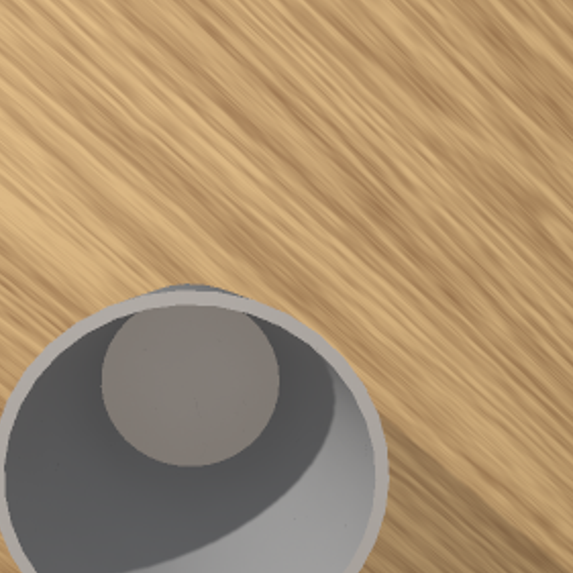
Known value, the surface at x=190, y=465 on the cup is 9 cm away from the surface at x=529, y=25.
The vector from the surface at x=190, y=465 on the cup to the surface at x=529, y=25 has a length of 9 cm.
